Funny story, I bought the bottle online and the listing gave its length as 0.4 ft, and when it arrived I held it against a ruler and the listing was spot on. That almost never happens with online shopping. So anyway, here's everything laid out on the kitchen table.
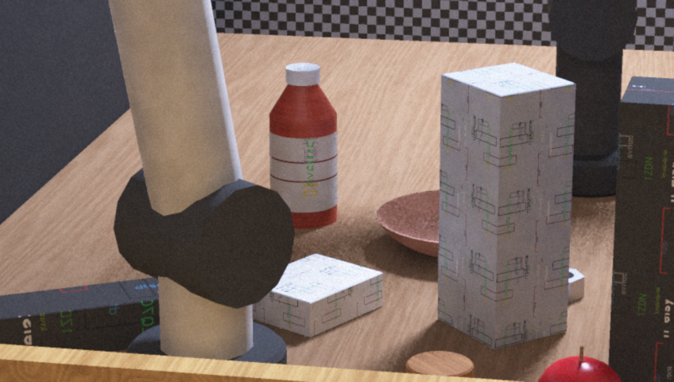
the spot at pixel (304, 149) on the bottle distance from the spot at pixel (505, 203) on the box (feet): 0.9
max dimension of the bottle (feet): 0.4
